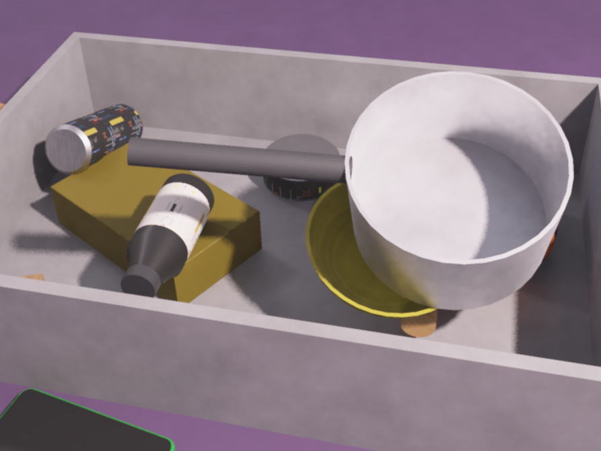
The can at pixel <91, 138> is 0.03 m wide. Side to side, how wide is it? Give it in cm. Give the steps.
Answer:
Physical size ~ 3.0 cm (as stated)
There's nothing to calculate: the width is 3.0 cm.
